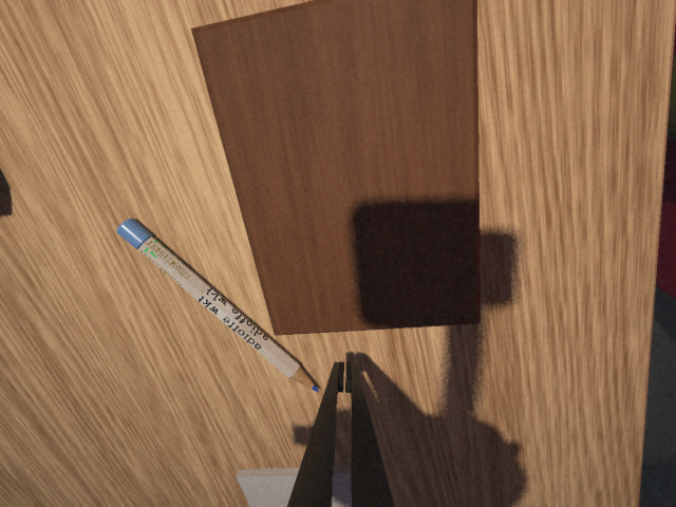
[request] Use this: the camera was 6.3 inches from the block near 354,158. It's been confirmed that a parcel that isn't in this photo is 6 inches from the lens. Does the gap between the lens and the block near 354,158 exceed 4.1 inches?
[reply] yes
